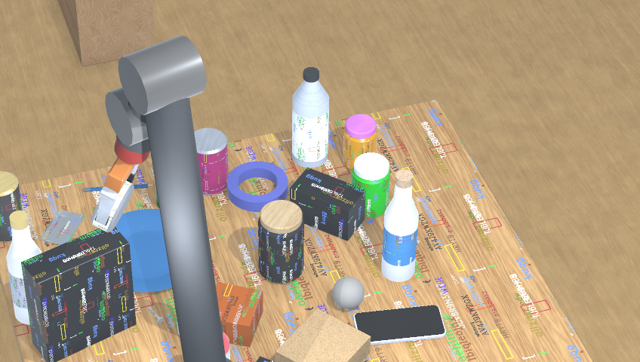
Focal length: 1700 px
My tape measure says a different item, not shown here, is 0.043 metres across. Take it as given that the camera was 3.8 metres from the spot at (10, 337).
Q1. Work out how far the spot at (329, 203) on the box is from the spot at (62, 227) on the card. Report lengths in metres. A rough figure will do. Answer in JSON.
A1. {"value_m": 0.5}

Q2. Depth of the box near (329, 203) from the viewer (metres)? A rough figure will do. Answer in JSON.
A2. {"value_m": 3}

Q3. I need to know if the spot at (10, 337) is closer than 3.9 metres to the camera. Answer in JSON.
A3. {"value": true}

